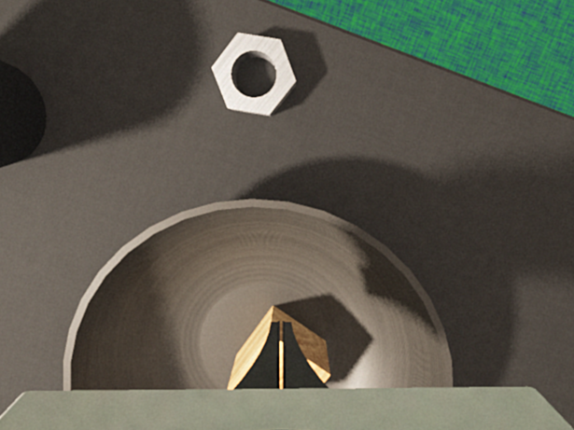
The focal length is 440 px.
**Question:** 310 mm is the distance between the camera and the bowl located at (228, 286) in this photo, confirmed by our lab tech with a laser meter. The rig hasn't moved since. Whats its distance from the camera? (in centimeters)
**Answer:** 31 centimetres

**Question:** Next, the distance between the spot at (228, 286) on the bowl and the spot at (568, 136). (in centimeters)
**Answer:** 25 centimetres

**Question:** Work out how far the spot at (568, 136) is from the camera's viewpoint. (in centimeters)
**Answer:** 29.3 centimetres

